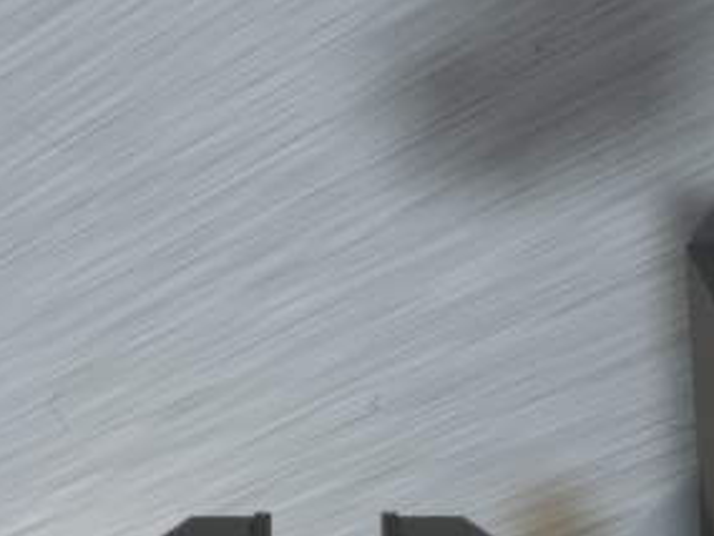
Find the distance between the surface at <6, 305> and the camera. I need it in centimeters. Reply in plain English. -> 24.3 cm or so.
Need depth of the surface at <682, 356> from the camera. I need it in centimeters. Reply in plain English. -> Estimated at 21.7 cm.
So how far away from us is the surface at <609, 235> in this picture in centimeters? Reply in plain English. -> 21.2 cm.
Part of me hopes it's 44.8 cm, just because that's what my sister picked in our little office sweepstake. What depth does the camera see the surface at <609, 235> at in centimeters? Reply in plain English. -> Depth: 21.2 cm.
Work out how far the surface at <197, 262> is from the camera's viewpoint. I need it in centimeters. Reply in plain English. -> Estimated at 23.1 cm.
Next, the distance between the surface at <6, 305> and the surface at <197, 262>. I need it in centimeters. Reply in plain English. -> Just about 5.2 cm.
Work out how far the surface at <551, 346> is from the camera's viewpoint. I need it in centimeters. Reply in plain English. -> That's 22.2 cm.
